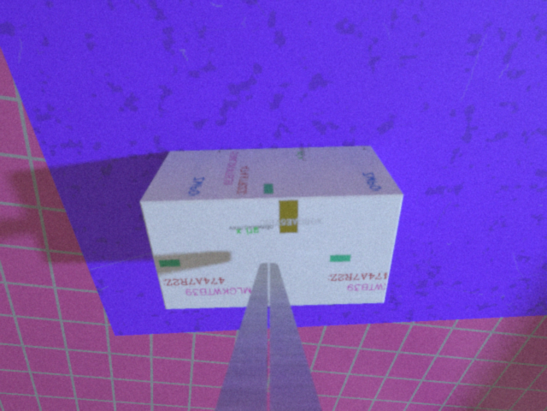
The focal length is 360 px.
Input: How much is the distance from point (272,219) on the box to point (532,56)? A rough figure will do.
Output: ~0.15m
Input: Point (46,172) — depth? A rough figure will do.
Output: ~0.2m
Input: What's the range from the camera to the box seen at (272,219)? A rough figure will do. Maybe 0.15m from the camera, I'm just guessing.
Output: ~0.16m
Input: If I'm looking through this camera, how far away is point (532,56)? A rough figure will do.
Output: ~0.18m
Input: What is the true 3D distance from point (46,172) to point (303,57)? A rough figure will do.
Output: ~0.15m
